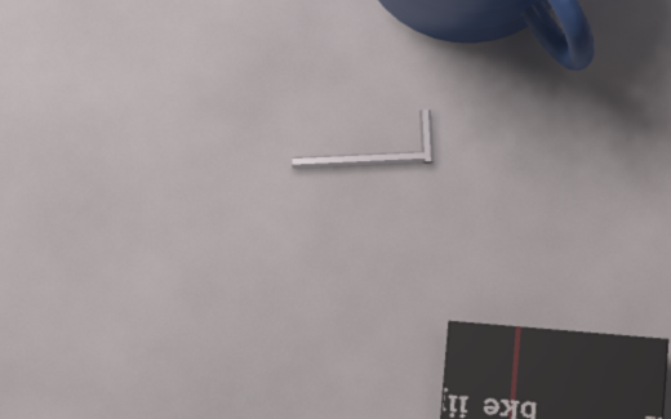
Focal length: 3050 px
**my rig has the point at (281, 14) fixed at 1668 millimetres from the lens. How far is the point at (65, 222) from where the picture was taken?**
1644 millimetres

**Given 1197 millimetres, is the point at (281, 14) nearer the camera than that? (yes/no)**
no

